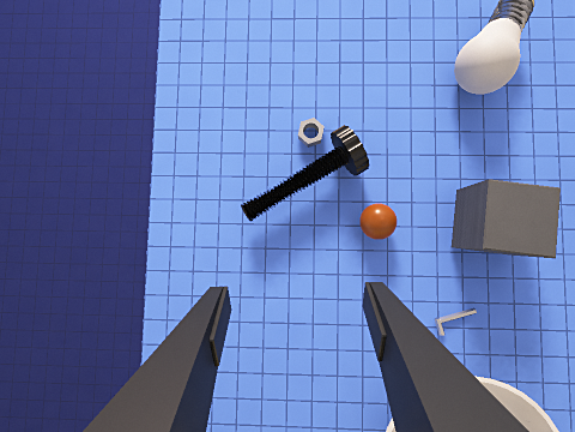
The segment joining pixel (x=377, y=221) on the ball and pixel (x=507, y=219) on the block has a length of 8.2 centimeters.
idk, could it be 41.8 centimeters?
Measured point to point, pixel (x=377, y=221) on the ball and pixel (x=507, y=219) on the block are 8.2 centimeters apart.
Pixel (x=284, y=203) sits 25.7 centimeters from the camera.
